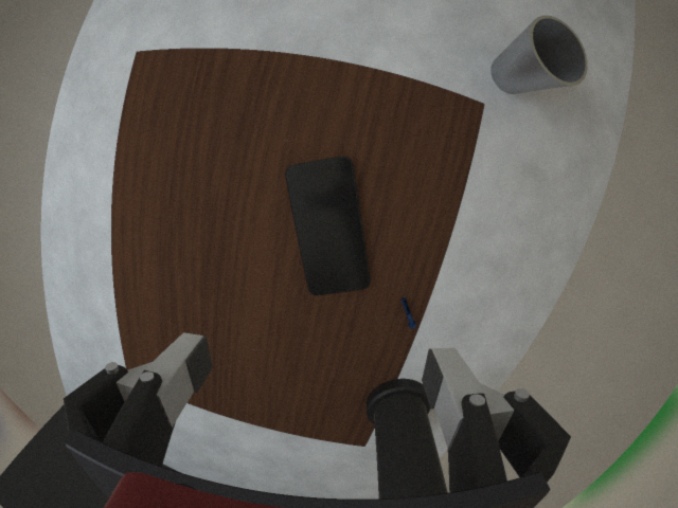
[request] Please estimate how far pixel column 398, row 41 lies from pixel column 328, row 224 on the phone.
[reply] 8.3 in.
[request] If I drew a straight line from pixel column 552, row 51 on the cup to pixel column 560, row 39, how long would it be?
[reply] 0.8 in.
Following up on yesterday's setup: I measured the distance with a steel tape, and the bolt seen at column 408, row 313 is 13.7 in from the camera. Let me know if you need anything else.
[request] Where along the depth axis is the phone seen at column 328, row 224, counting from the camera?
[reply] 12.6 in.
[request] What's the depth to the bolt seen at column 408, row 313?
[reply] 13.7 in.
